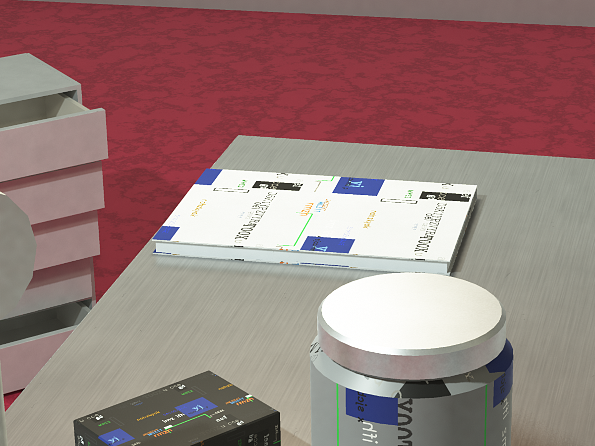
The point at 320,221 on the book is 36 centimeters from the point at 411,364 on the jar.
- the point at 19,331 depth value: 217 centimeters.
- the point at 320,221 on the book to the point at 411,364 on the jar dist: 36 centimeters.
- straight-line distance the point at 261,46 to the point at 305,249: 246.2 centimeters.
